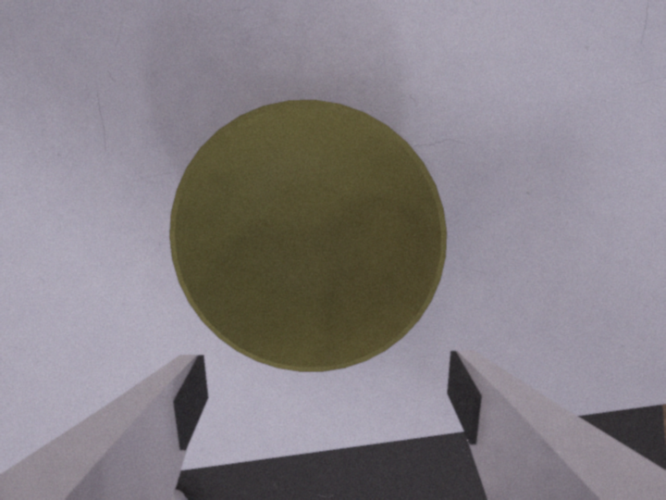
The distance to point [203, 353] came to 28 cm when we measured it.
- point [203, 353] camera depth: 28 cm
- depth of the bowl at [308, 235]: 25.5 cm
